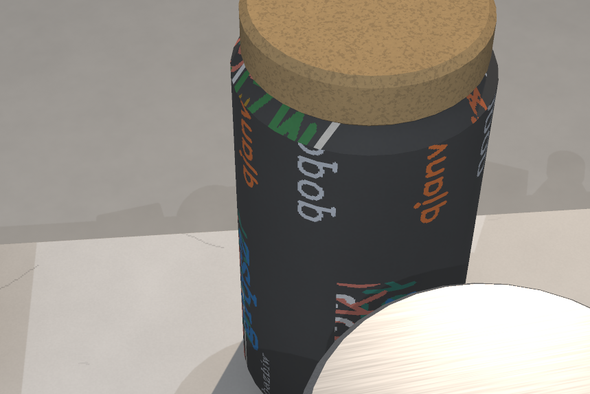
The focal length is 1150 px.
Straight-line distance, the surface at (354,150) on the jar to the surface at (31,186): 138.9cm.
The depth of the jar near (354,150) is 26.9cm.
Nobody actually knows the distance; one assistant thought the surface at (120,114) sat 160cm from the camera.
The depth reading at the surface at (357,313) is 31cm.
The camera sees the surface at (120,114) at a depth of 171.2cm.
